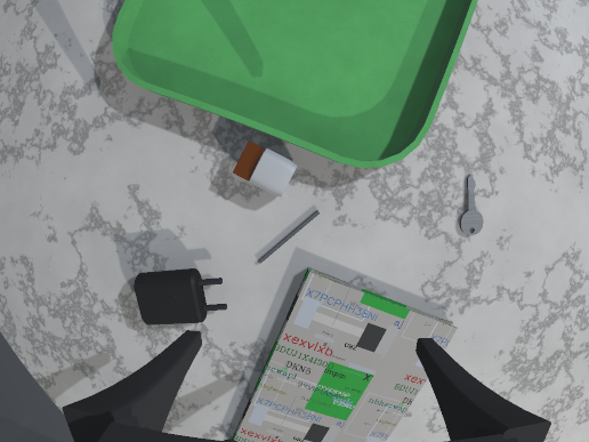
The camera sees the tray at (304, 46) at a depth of 22.4 cm.
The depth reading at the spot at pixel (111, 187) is 24.6 cm.
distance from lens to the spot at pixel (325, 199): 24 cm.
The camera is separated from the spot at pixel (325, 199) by 24 cm.
